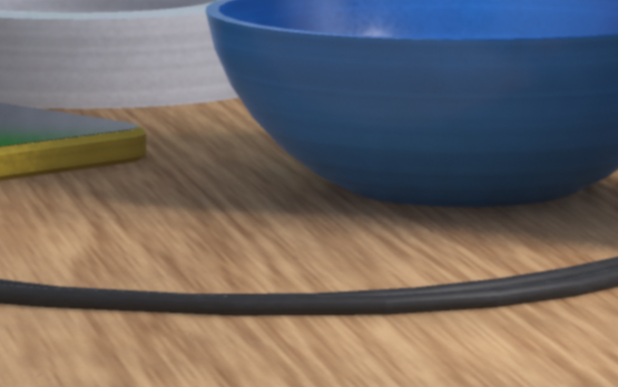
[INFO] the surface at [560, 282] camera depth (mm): 791
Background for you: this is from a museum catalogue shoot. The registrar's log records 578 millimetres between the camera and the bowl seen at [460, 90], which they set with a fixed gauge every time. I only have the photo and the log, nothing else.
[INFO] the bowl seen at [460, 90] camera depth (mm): 578
